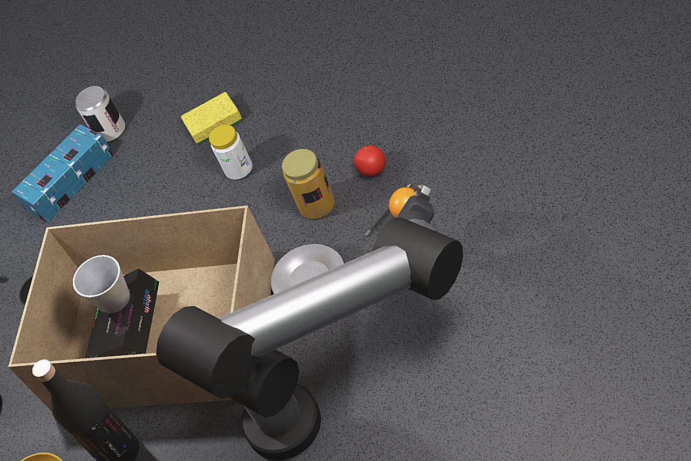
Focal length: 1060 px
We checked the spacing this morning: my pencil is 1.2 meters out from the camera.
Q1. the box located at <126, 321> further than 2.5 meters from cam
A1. No.

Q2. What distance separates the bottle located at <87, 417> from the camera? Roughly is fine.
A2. Around 1.7 meters.

